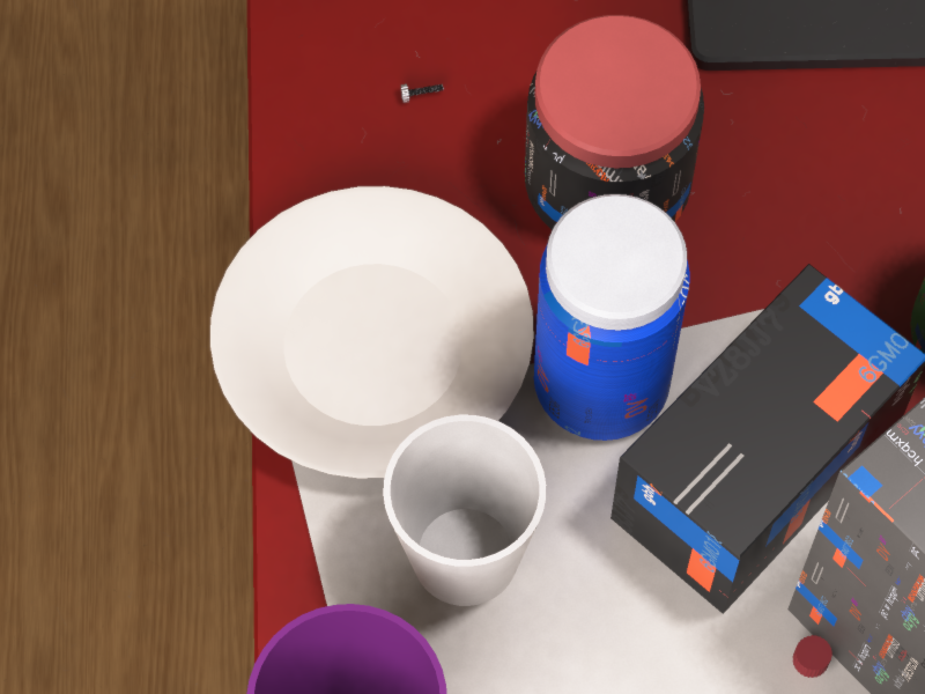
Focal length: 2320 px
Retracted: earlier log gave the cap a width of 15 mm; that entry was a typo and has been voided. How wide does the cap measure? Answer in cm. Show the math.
Depth ≈ 106.1 cm
Edge pixels: (796, 648), (828, 664)
Apparent span = √((828 − 796)² + (664 − 648)²) = 36 px
True span = depth × apparent span / focal length = 106.1 × 36 / 2320 = 1.6 cm
